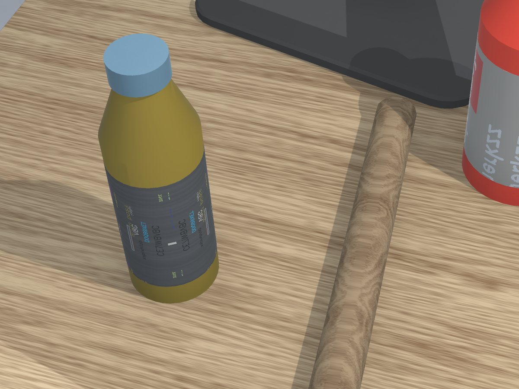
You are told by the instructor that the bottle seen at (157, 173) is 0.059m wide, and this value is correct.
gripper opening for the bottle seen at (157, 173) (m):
0.059
